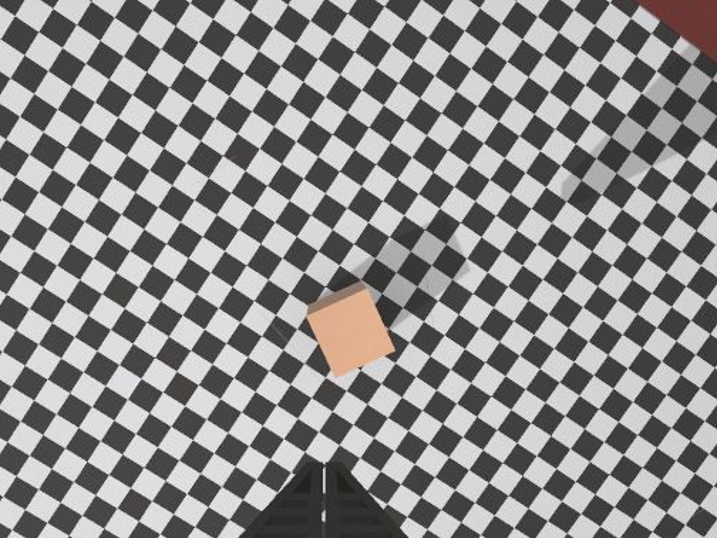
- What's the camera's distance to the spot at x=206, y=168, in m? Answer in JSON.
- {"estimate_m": 0.231}
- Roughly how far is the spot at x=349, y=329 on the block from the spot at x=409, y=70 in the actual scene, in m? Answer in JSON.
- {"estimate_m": 0.114}
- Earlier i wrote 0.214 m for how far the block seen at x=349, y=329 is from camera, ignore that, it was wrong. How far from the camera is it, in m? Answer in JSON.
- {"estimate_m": 0.204}
